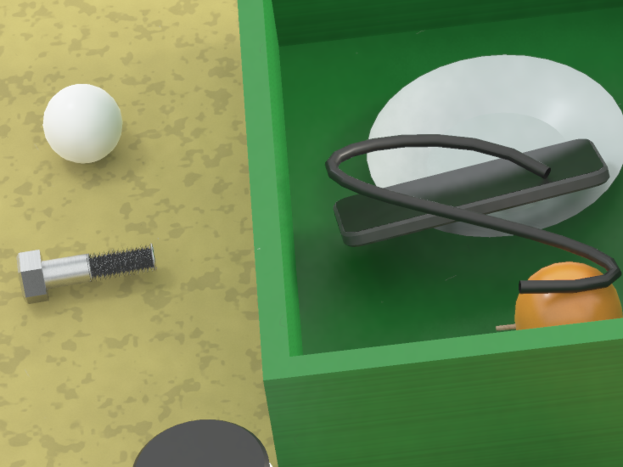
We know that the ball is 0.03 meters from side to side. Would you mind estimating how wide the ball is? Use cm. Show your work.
Actual size = 3.0 cm (from the question)
No estimate is needed, so the answer is 3.0 cm.
